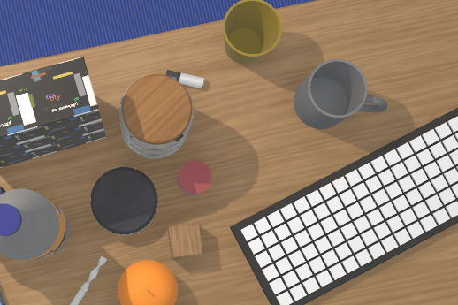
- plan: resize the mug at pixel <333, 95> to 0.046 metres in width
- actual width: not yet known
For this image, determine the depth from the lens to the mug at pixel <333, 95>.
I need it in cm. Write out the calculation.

Actual size ~ 9.3 cm
Edges: (294, 105), (366, 82)
Size in pixels = sqrt((366 - 294)**2 + (105 - 82)**2) = 76 px
Focal length ~ 840 px
Depth = focal length * actual size / size in pixels = 840 * 9.3 / 76 = 102.8 cm
